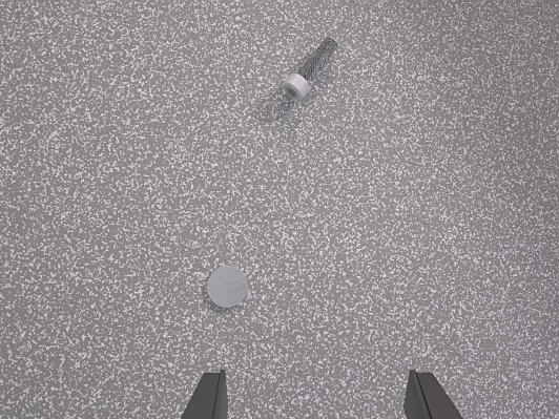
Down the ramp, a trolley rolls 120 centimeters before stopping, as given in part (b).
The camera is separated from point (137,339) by 21.2 centimeters.
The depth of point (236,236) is 22.5 centimeters.
